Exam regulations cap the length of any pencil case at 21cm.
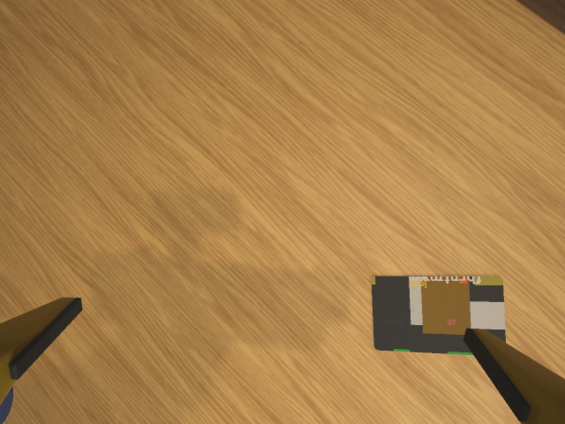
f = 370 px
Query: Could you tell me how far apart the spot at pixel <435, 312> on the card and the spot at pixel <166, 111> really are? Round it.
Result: 26cm
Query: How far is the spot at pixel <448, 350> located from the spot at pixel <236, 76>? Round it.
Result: 26cm
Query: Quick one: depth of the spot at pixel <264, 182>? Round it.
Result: 29cm
